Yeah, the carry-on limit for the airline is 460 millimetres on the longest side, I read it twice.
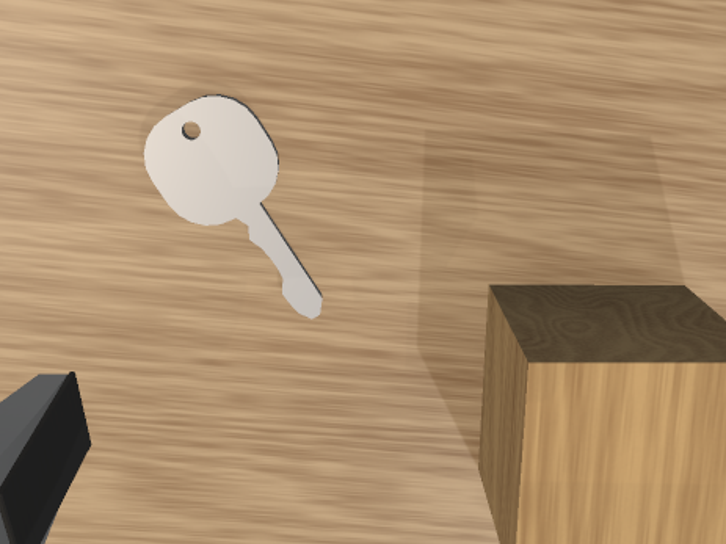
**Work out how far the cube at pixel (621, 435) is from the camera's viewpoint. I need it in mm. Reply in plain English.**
Looks like 177 millimetres.

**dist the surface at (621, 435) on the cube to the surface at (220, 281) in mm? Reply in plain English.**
Approximately 95 millimetres.

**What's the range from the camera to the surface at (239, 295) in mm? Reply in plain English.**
Somewhere near 217 millimetres.

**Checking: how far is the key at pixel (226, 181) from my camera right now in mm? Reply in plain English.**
The depth is 206 millimetres.

